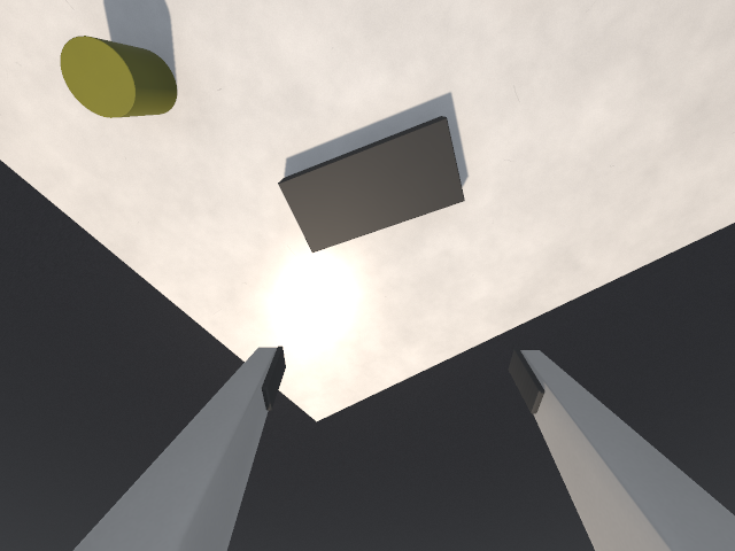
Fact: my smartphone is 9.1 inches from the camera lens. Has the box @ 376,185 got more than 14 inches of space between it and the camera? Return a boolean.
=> False
